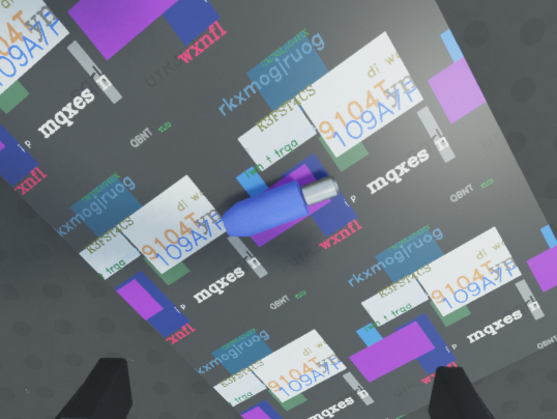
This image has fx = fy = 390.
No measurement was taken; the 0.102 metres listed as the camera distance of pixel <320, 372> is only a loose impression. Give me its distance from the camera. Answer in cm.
18.7 centimetres
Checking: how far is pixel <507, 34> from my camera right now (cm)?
14.4 centimetres
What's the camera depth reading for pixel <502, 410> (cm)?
21.2 centimetres
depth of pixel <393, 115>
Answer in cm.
14.1 centimetres
